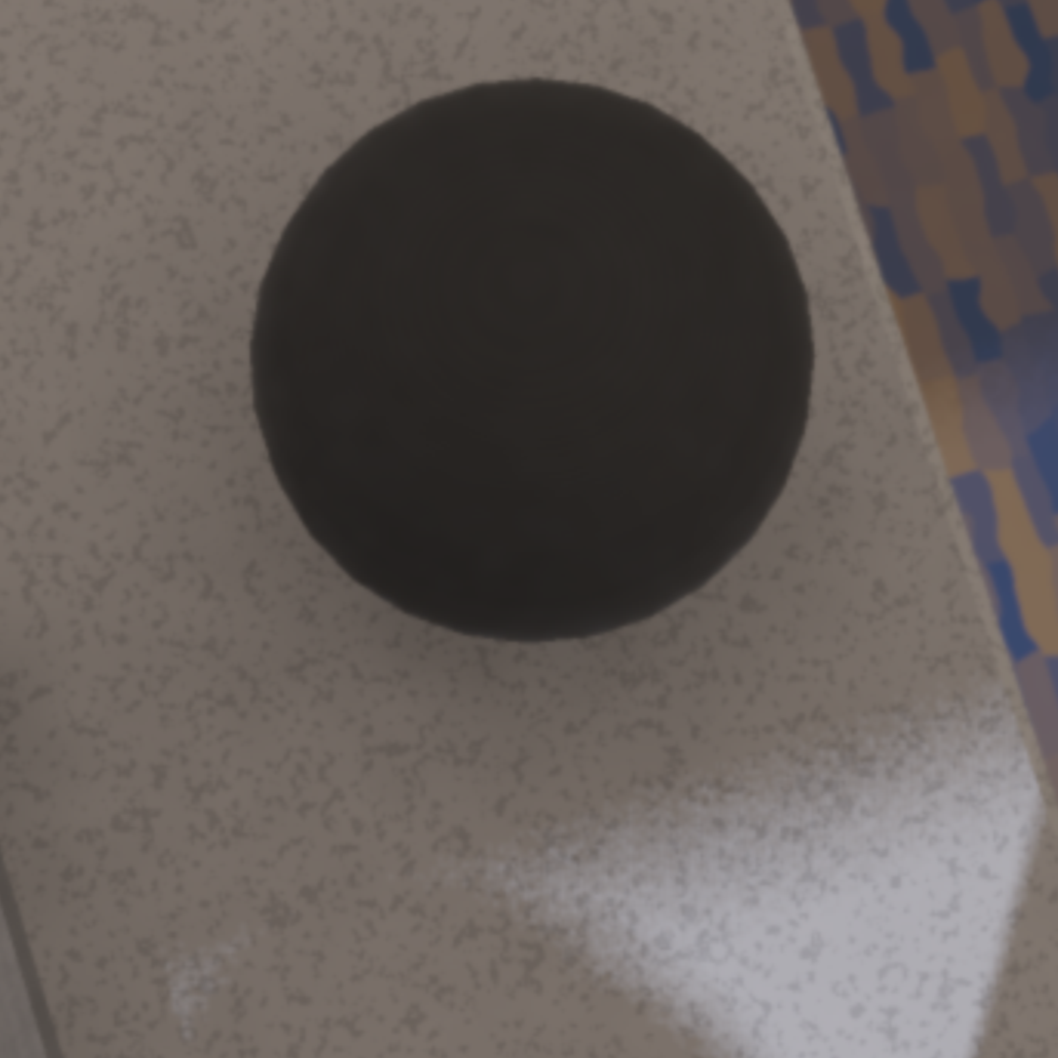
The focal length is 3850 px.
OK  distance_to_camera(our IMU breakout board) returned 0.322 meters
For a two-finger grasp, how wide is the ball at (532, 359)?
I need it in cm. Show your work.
Distance: about 44.2 cm
Edges: (333, 559), (730, 162)
Size in the image = sqrt((730 - 333)^2 + (559 - 162)^2) = 561 px
Actual size = distance * size in the image / focal length = 44.2 * 561 / 3850 = 6.4 cm
